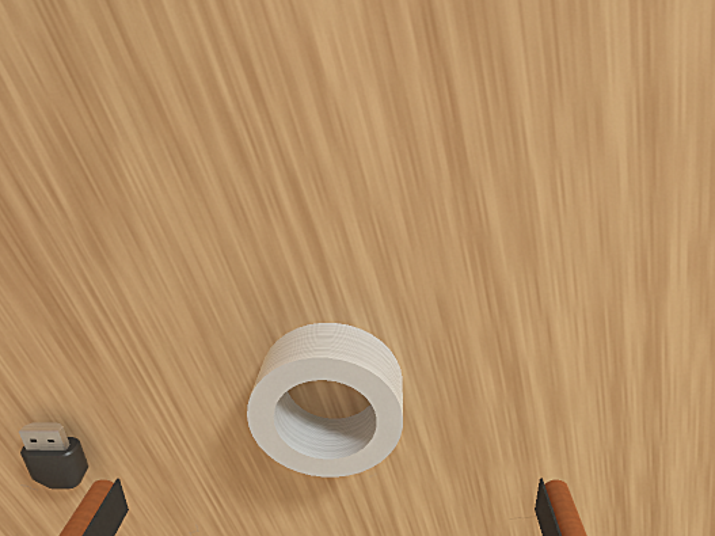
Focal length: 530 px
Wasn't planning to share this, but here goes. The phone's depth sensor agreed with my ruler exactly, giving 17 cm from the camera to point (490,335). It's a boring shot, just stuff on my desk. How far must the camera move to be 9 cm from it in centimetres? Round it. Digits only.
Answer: 8
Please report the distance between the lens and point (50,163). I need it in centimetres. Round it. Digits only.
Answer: 16
